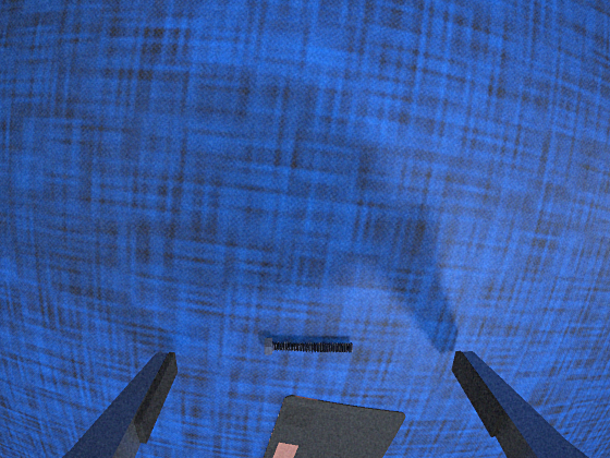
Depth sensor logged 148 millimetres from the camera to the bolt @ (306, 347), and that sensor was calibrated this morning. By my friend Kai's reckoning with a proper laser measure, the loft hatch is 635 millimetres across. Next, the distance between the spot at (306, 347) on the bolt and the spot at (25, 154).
138 millimetres
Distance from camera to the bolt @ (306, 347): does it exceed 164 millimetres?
No
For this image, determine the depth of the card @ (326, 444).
168 millimetres
